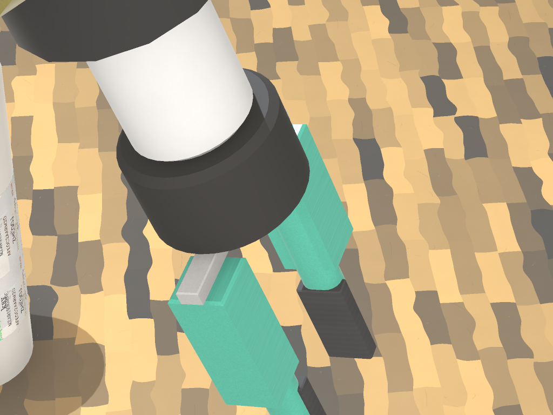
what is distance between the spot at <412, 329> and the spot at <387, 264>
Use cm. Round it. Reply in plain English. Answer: Roughly 7 centimetres in a straight line.
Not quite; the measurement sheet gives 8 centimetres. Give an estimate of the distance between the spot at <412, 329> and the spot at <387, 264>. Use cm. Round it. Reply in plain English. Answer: Straight line: 8 centimetres.
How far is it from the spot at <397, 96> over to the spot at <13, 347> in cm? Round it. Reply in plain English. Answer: 49 centimetres
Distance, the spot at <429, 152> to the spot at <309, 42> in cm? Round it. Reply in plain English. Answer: I get 20 centimetres.
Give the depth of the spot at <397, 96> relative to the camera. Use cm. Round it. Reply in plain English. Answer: 155 centimetres.
